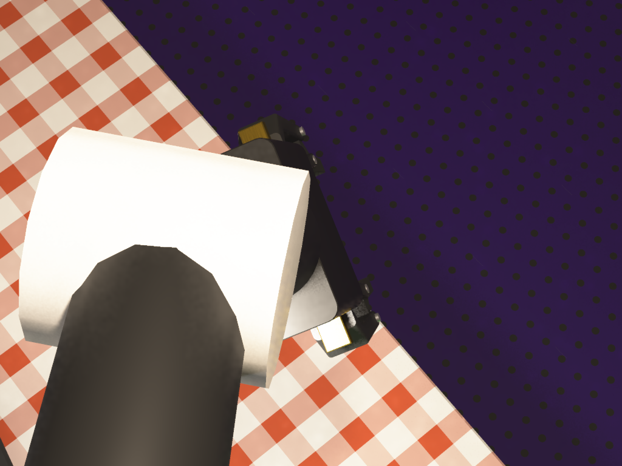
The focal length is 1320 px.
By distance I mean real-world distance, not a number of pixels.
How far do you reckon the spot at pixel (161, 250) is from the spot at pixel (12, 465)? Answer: Approx. 644 mm.
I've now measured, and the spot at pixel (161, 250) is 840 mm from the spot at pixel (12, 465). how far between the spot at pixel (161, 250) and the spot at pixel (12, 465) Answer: 840 mm.
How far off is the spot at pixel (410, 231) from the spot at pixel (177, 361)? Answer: Approx. 2223 mm.
